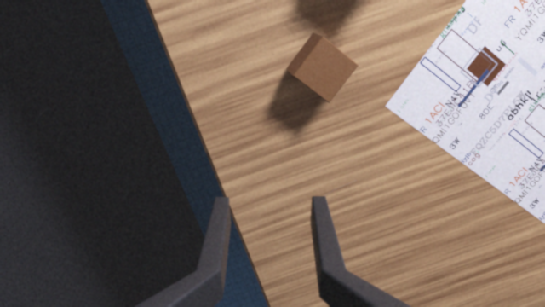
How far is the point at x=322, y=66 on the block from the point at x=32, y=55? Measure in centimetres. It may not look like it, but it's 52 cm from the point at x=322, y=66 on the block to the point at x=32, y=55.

52 cm

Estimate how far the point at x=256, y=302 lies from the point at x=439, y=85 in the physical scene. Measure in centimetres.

126 cm

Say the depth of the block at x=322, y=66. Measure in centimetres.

23 cm

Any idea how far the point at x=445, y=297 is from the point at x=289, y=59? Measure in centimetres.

21 cm

